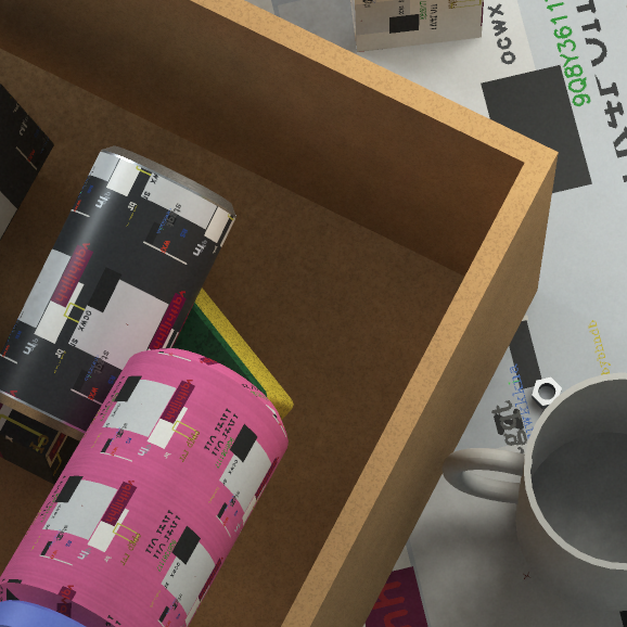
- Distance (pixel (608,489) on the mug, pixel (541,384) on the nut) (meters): 0.06
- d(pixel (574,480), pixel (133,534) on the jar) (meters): 0.3
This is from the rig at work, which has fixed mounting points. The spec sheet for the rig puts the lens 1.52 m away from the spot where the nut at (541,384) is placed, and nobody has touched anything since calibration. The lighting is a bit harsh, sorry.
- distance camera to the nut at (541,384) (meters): 1.52
